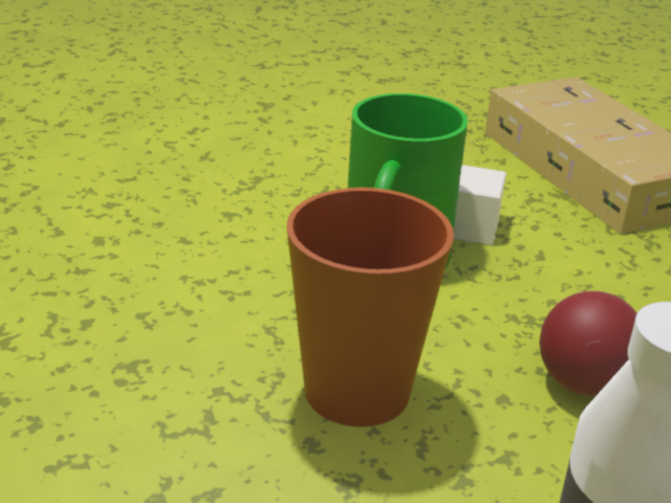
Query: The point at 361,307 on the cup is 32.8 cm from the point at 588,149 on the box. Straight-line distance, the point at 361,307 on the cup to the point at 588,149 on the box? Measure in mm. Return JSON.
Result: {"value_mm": 328}
